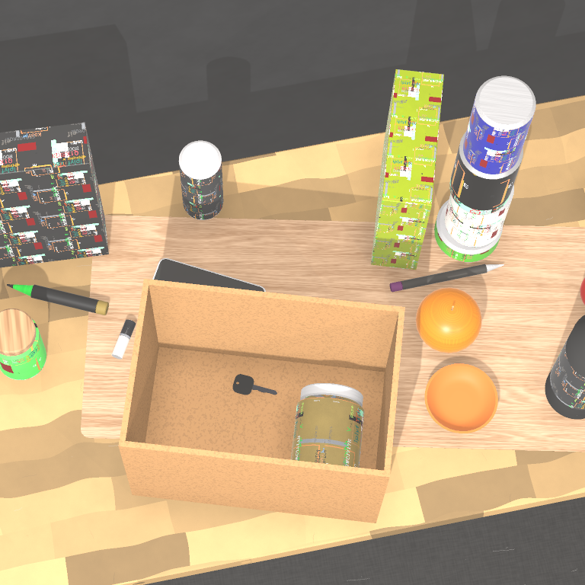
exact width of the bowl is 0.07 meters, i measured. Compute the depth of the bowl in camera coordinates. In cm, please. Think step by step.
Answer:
Real size: about 7.0 cm (from the question)
Edge pixels: (435, 372), (486, 423)
Apparent size = sqrt((486 - 435)^2 + (423 - 372)^2) = 72 px
Focal length: about 1660 px
Distance = focal length * real size / apparent size = 1660 * 7.0 / 72 = 161.4 cm
